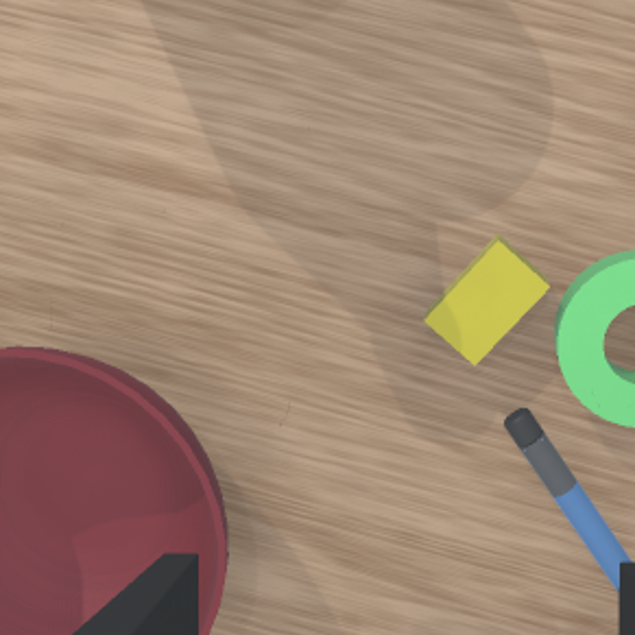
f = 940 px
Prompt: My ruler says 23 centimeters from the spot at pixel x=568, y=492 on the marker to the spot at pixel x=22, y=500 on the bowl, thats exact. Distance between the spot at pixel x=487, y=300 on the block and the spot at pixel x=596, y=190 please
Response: The spot at pixel x=487, y=300 on the block and the spot at pixel x=596, y=190 are 5.9 centimeters apart.

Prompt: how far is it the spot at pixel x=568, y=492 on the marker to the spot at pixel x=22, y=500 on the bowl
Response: A string stretched from the spot at pixel x=568, y=492 on the marker to the spot at pixel x=22, y=500 on the bowl would measure 23 centimeters.

